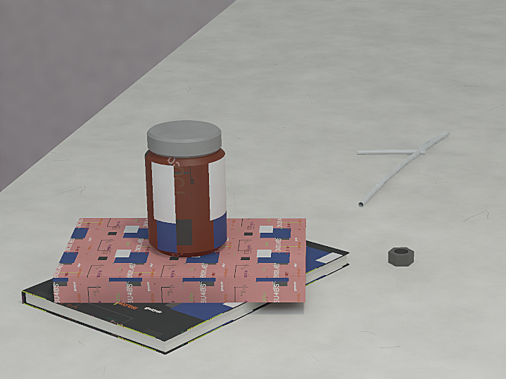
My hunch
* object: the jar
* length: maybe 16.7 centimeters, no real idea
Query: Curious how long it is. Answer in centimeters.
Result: around 10.9 centimeters
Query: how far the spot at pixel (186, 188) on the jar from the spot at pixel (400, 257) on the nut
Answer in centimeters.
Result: around 20.4 centimeters
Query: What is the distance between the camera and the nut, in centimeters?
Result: around 117.2 centimeters
